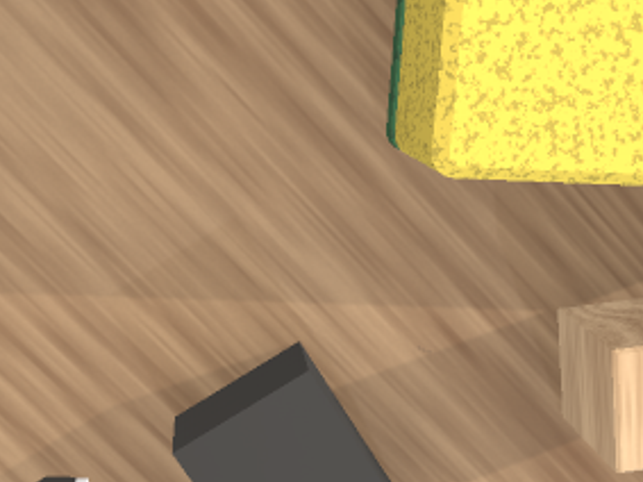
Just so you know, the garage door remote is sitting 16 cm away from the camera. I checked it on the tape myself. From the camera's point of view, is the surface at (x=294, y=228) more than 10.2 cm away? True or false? true
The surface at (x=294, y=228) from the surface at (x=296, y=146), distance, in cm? 1.5 cm
